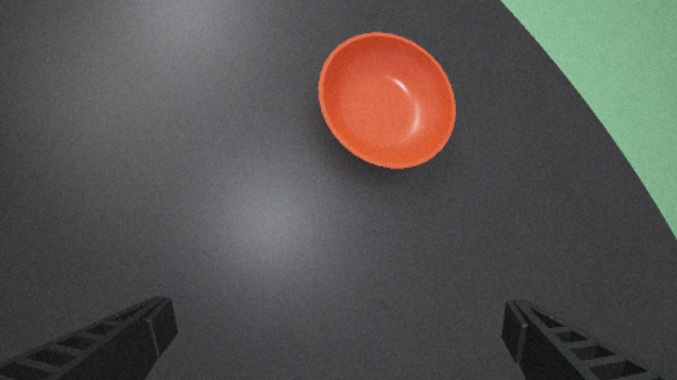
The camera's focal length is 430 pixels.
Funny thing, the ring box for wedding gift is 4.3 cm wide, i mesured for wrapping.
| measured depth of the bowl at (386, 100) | 31.4 cm. |
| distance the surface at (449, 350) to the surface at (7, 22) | 43.3 cm. |
